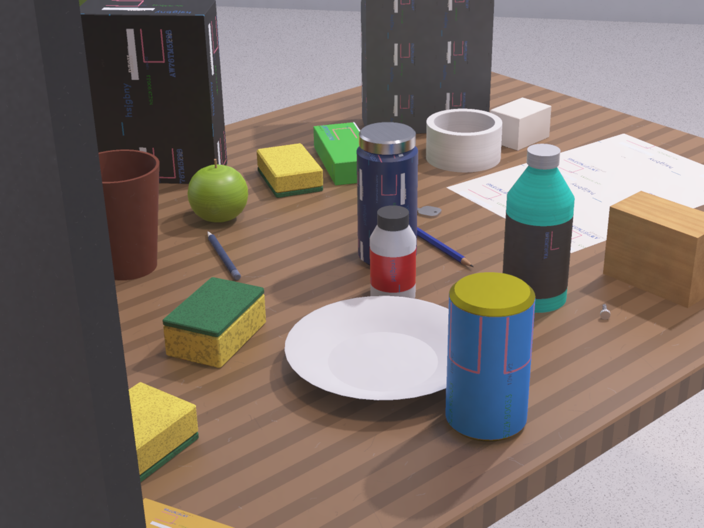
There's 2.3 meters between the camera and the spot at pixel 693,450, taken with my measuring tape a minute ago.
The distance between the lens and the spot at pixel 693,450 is 2.3 meters.
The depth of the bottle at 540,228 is 1.182 meters.
